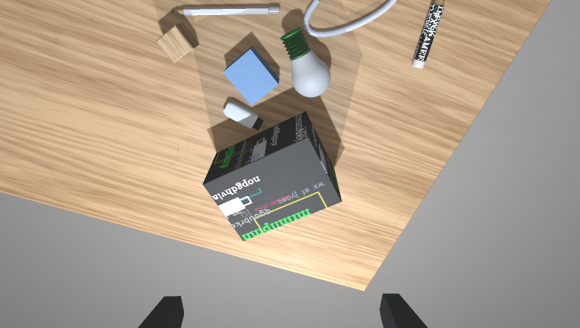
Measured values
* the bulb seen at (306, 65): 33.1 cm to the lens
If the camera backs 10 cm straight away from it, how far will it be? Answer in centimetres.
43.1 cm
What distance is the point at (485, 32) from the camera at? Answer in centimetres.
around 34.8 cm
